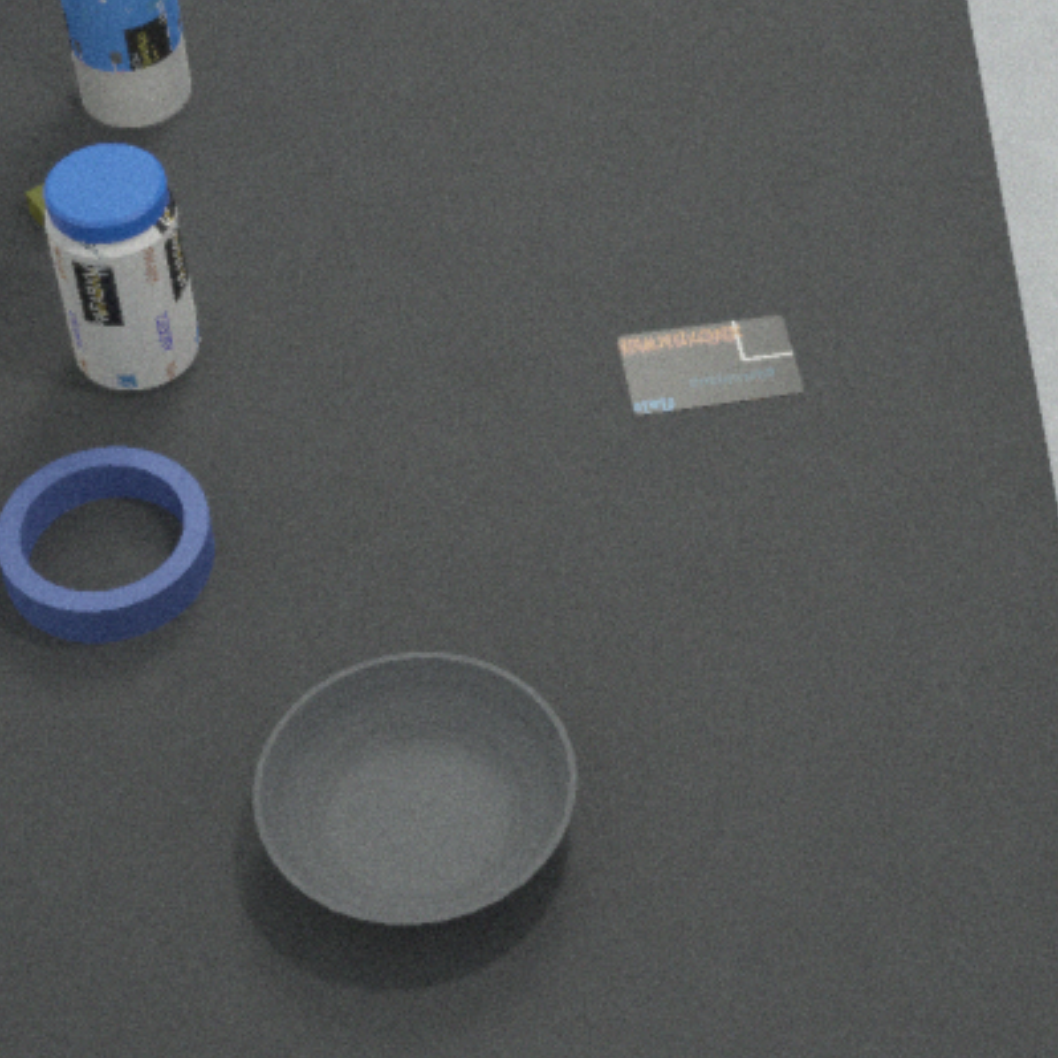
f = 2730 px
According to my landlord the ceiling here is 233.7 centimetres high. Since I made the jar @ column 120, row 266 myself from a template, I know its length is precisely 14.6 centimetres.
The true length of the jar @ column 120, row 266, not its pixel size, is 14.6 centimetres.
